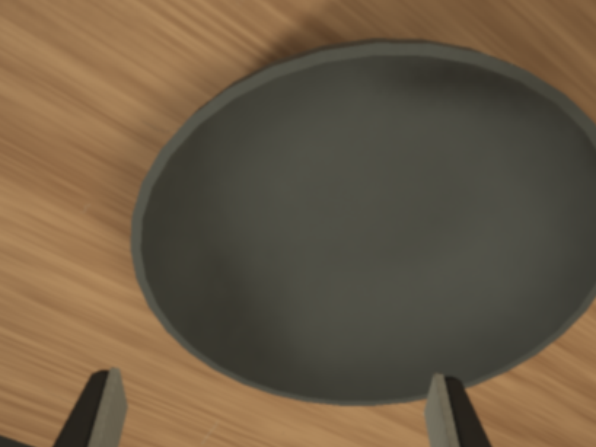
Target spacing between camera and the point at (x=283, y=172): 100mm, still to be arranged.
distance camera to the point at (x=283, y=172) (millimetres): 206
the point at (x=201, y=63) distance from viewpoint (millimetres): 184
